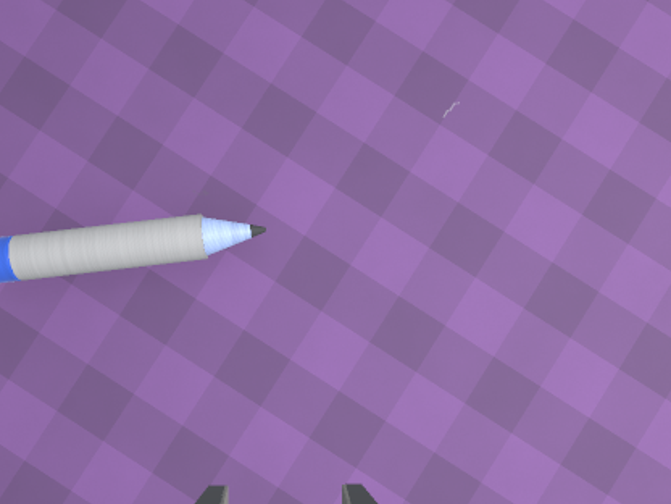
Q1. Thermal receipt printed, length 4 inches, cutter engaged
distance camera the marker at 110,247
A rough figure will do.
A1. 8 inches

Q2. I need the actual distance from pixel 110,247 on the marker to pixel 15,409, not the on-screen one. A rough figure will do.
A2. 3 inches

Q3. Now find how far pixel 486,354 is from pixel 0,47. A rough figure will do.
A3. 9 inches

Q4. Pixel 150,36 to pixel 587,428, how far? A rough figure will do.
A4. 9 inches

